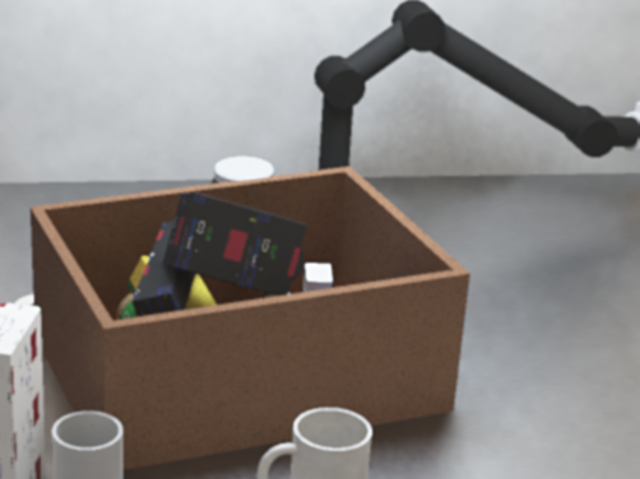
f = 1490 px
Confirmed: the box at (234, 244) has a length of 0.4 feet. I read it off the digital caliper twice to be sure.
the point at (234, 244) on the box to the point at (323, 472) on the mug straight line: 0.8 feet
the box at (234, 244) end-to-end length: 0.4 feet
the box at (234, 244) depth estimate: 4.7 feet
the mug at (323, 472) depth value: 4.2 feet
